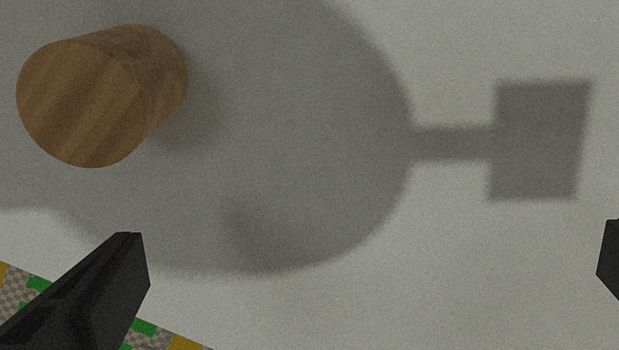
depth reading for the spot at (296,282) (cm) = 16.6
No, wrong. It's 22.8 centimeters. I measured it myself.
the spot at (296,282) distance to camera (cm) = 22.8
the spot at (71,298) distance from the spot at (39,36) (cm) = 11.9
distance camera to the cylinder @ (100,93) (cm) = 14.9
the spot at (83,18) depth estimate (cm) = 19.1
